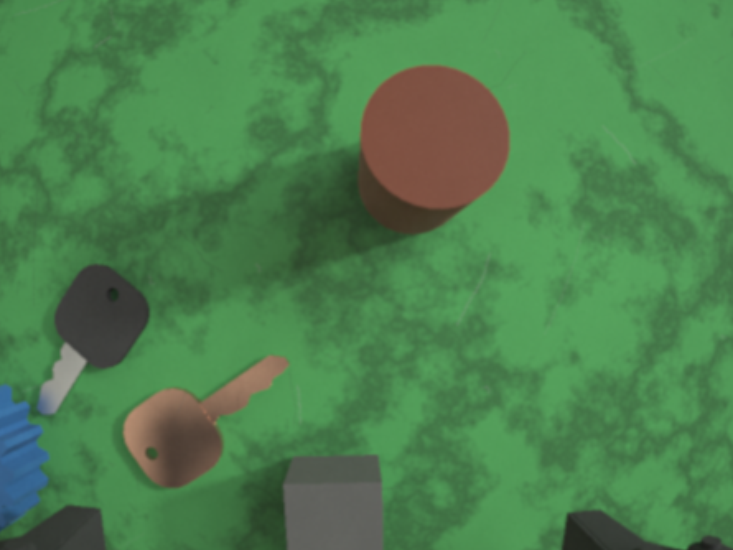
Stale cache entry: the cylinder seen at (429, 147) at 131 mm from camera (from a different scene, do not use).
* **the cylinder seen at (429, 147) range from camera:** 105 mm.
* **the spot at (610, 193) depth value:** 153 mm.
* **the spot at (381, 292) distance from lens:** 150 mm.
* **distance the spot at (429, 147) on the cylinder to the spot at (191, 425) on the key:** 97 mm.
